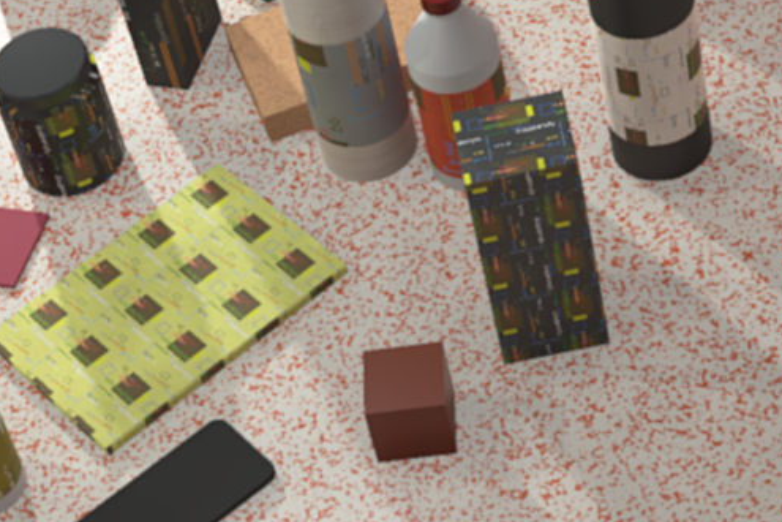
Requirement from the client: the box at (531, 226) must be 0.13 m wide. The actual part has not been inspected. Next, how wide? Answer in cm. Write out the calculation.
Depth: about 196.0 cm
Endpoints: (475, 239), (587, 216)
Span in the image = sqrt((587 - 475)^2 + (239 - 216)^2) = 114 px
Focal length: about 2870 px
Physical span = depth * span in the image / focal length = 196.0 * 114 / 2870 = 7.8 cm
